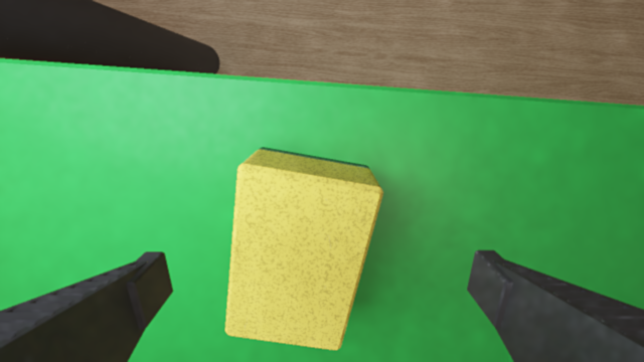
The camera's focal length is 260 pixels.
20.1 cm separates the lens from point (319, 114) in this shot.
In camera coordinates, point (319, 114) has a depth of 20.1 cm.
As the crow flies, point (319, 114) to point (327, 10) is 98 cm.
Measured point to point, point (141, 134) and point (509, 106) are 28.5 cm apart.
